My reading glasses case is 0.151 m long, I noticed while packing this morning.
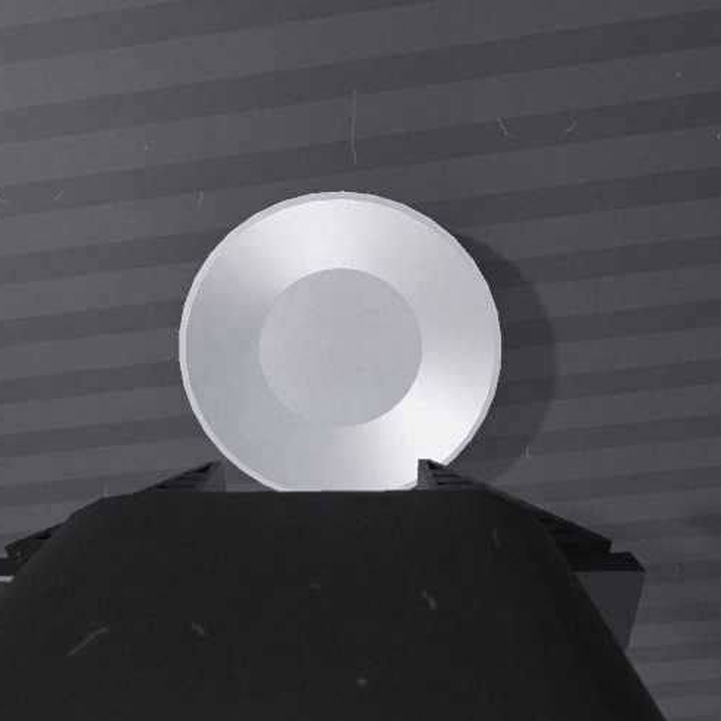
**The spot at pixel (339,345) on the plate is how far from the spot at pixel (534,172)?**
Around 0.119 m

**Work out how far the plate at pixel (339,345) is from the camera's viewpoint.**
Around 0.222 m

